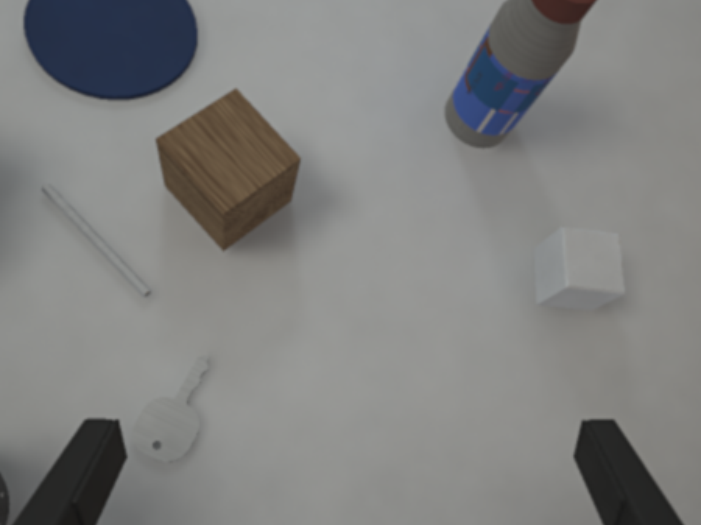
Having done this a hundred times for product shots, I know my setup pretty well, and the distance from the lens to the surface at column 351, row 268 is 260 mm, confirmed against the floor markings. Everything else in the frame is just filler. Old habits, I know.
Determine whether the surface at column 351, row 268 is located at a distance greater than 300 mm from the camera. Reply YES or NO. NO
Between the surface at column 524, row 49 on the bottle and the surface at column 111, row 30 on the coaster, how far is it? 172 mm
